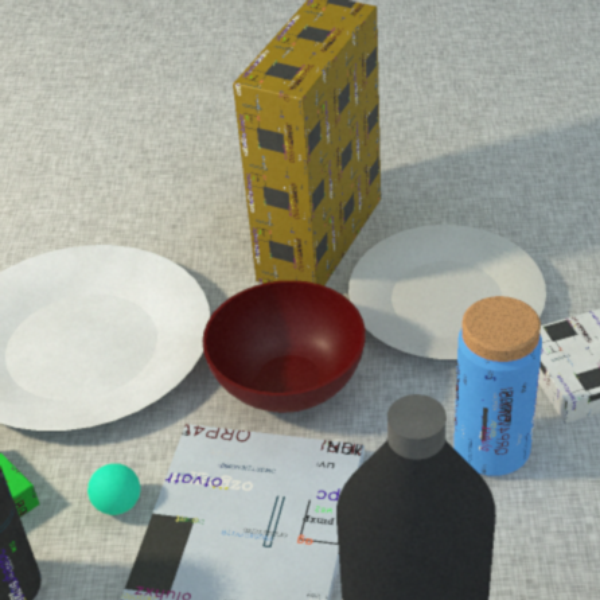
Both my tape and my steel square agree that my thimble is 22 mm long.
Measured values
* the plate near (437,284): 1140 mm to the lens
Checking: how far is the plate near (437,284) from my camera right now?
From what you told me, 1140 mm.
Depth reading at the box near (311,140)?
It's 1018 mm away.
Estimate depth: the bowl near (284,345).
It's 1078 mm away.
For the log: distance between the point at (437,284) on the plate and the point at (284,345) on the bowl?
159 mm
